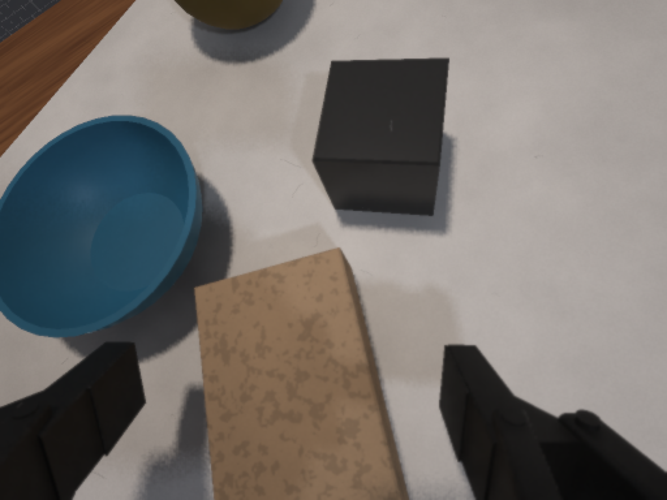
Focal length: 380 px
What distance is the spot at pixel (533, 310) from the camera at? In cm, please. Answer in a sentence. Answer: The depth is 13.8 cm.
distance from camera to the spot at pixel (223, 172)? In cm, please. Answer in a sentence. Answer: It's about 18.4 cm away.
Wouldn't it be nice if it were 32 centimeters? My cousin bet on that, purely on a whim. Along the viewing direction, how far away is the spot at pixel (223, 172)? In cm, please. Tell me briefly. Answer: About 18.4 cm.
